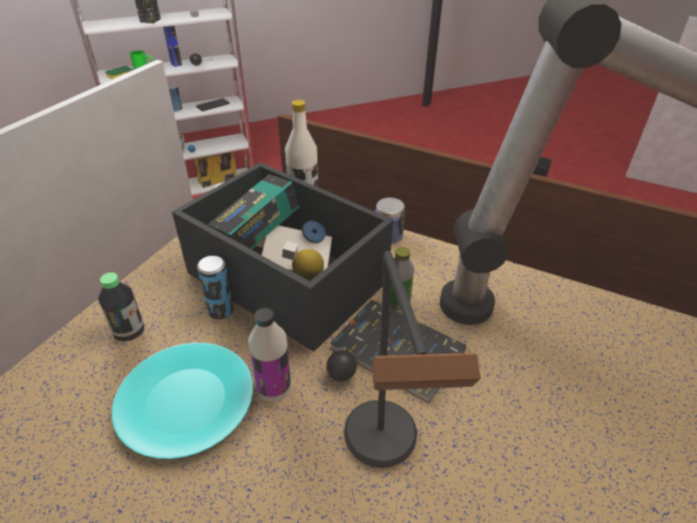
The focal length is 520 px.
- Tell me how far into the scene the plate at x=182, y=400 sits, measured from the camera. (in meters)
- 0.934 metres
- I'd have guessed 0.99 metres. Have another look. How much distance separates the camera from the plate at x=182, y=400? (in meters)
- 0.934 metres
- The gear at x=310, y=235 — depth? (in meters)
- 1.149 metres
